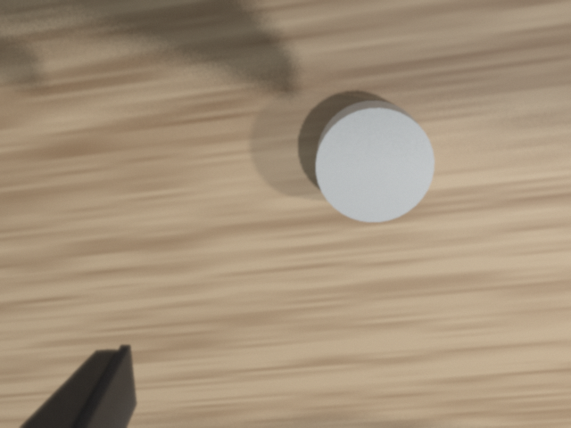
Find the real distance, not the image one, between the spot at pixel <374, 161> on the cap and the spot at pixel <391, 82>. About 0.03 meters.
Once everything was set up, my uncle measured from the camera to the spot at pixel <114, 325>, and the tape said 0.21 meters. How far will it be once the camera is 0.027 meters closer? 0.183 meters.
